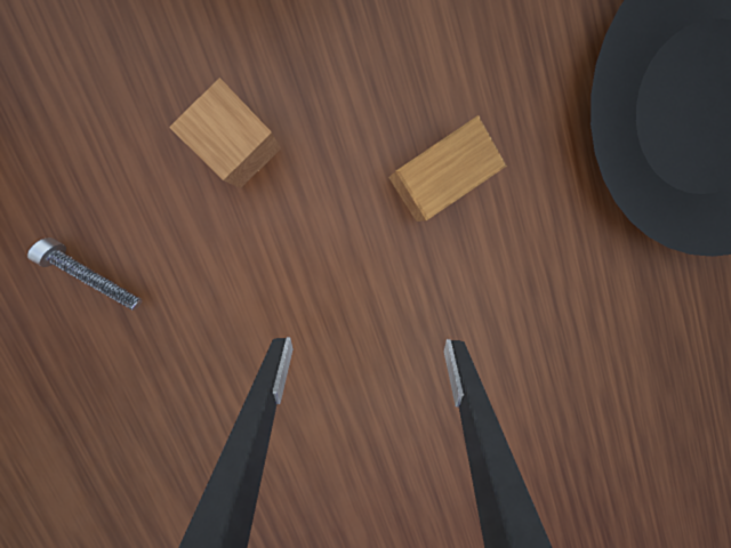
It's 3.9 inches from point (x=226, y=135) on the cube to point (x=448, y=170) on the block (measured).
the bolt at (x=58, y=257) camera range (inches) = 6.2
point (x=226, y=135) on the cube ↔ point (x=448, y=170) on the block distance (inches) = 3.9
